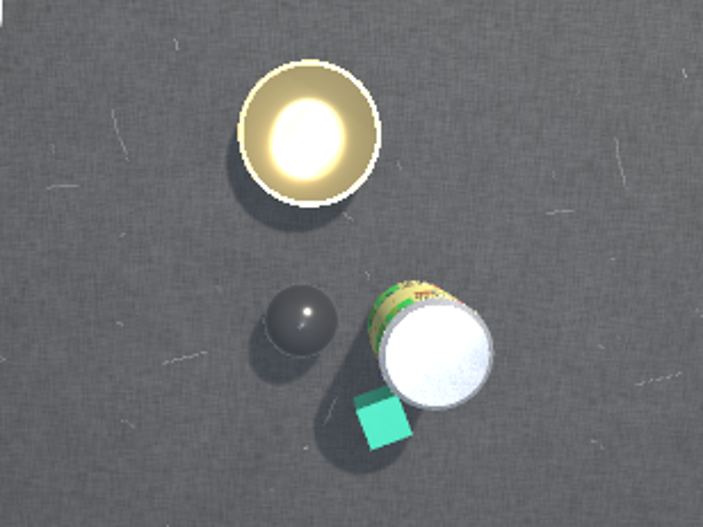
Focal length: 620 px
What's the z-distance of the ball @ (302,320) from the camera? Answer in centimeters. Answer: Maybe 44.4 cm.
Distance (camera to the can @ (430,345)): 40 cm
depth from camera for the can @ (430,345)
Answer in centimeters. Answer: The stated value is 40 cm.
